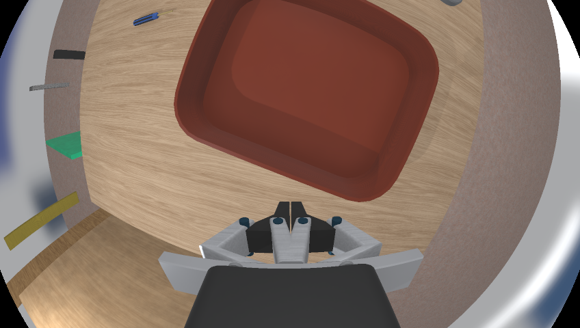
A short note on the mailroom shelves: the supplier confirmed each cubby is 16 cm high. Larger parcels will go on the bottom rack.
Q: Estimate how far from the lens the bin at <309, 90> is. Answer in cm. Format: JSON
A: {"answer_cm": 27.3}
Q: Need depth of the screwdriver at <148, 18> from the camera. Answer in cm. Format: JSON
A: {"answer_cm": 22.4}
